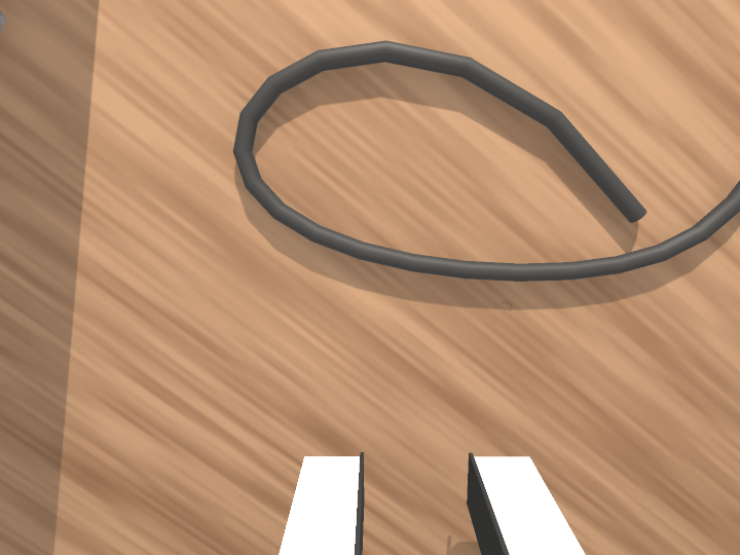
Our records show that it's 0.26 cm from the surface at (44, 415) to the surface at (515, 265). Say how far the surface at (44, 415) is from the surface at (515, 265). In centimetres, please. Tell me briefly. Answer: About 13.5 cm, going by the photo. Is 0.26 cm a typo?
